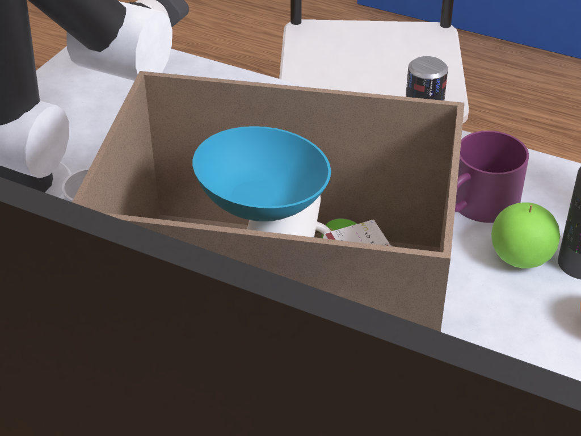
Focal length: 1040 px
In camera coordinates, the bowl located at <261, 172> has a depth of 119.7 centimetres.
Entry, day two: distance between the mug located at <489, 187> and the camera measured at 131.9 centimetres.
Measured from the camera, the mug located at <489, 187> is 131.9 centimetres away.
